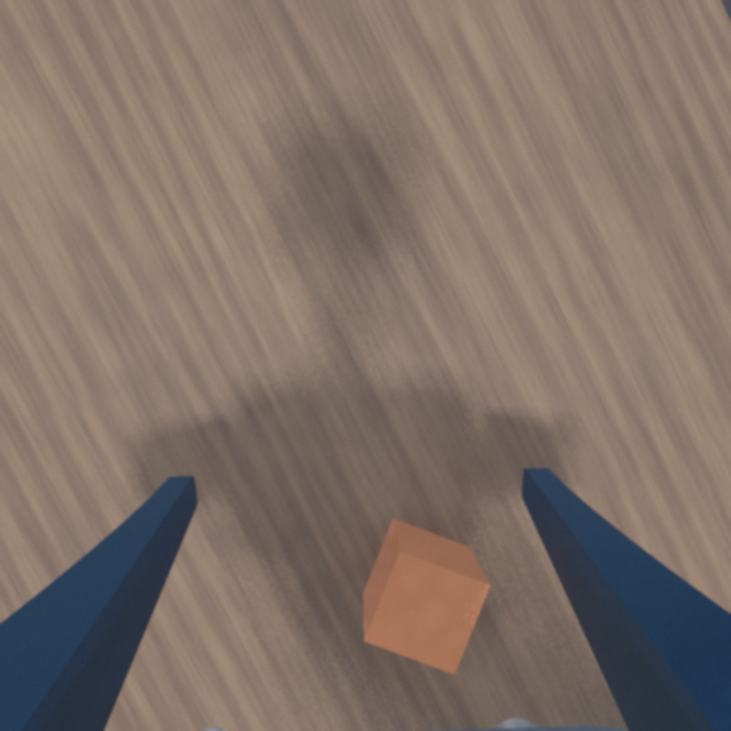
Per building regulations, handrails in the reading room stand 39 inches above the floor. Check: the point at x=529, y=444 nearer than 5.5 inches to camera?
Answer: nope
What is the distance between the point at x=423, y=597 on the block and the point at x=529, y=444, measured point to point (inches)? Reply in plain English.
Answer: A string stretched from the point at x=423, y=597 on the block to the point at x=529, y=444 would measure 2.8 inches.
